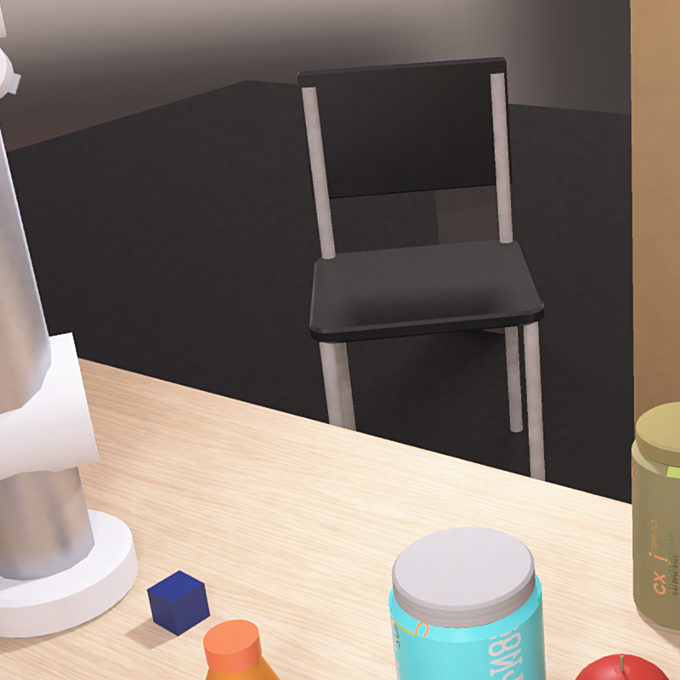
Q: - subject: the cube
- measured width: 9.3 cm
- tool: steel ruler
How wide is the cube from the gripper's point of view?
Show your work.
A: Physical size ~ 9.3 cm (given)
So the width is 9.3 cm.
